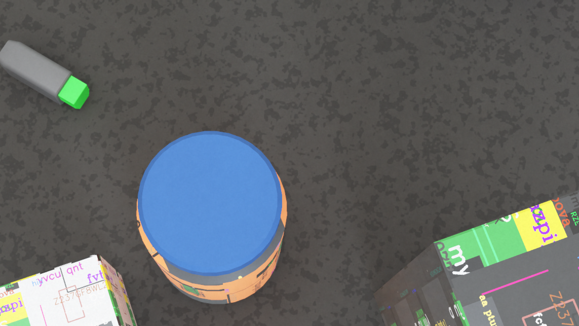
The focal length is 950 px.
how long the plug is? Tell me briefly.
It's about 51mm long.
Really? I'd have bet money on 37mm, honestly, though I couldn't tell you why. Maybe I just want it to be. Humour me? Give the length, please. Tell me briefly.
51mm, roughly.
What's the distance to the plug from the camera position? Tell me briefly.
The plug sits about 500mm away.
